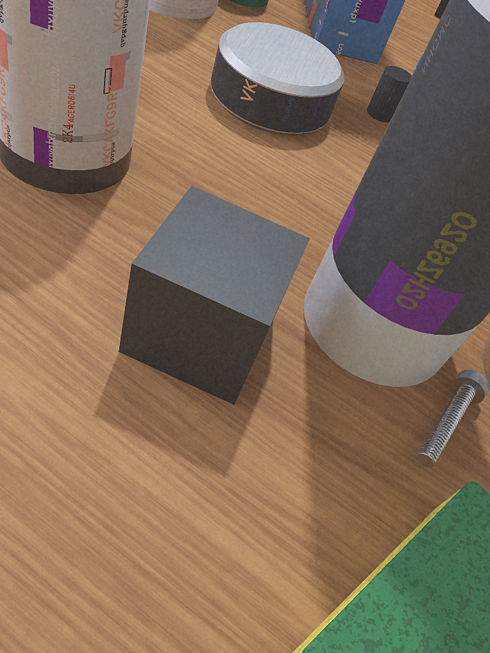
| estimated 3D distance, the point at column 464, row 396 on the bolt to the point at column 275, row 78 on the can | 21.8 centimetres |
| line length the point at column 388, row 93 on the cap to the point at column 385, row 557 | 31.8 centimetres |
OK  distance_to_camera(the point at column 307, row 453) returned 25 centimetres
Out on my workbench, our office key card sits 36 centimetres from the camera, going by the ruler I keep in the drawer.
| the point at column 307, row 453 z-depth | 25 centimetres |
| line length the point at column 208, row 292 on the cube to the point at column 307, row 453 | 8.4 centimetres |
